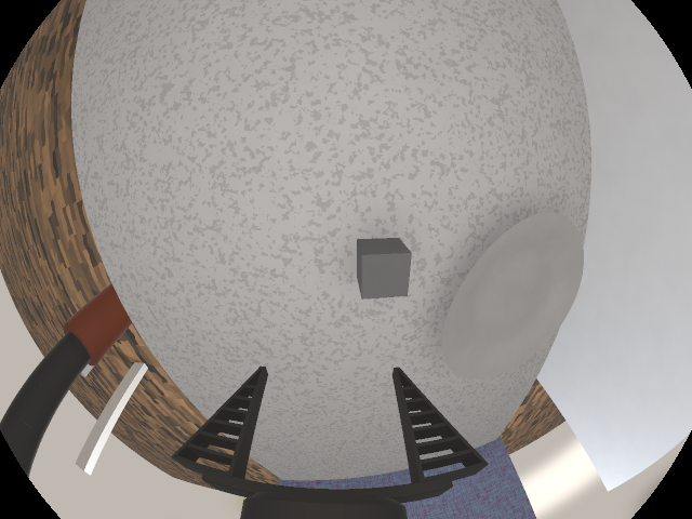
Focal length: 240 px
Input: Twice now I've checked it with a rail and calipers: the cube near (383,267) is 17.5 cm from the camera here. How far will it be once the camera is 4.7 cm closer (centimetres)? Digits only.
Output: 12.8
